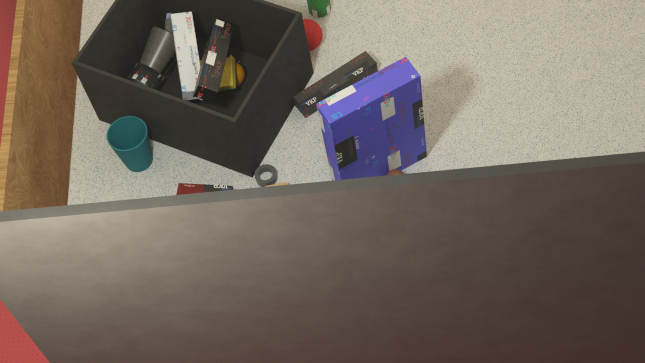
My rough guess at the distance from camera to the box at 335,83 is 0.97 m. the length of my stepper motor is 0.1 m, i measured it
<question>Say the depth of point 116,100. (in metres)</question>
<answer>About 2.7 m.</answer>
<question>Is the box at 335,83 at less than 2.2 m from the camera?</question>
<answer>No.</answer>
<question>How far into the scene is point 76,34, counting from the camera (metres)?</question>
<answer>About 3.25 m.</answer>
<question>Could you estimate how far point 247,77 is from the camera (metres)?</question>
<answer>About 2.84 m.</answer>
